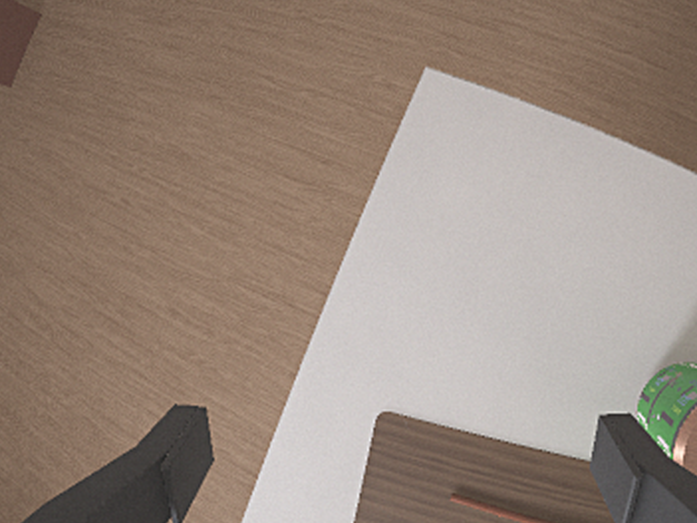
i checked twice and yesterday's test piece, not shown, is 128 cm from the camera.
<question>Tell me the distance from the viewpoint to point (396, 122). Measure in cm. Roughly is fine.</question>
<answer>123 cm.</answer>
